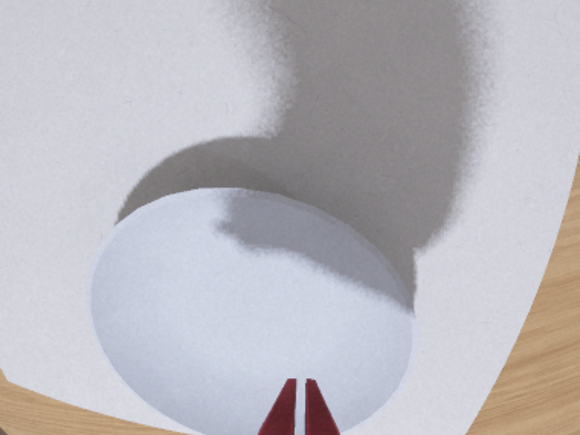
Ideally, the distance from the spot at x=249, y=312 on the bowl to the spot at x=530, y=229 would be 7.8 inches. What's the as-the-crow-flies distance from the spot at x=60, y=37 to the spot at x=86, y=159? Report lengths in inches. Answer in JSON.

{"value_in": 2.8}

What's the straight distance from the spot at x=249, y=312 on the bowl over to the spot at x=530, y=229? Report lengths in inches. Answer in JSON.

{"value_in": 6.6}

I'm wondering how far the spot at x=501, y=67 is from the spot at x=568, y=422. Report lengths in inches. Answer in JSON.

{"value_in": 13.3}

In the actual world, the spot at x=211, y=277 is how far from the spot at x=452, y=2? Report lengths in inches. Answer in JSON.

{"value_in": 7.3}

